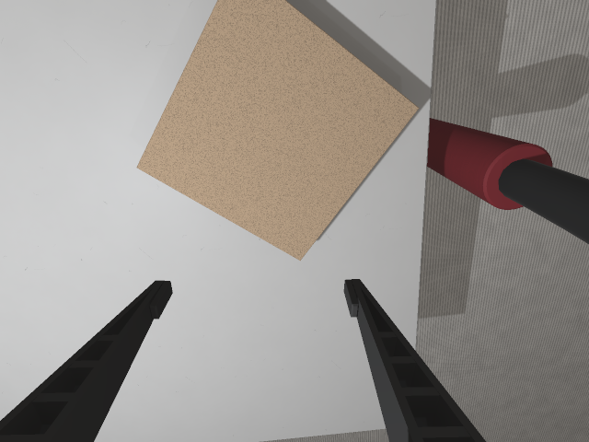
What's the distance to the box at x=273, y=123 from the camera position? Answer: The camera is 34.3 cm from the box at x=273, y=123.
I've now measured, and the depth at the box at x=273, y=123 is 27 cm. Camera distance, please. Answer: That's 27 cm.
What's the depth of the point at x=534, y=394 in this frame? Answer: The depth is 126.3 cm.
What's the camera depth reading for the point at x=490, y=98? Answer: The depth is 80.2 cm.
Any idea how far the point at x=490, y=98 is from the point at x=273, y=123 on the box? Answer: I get 77.4 cm.
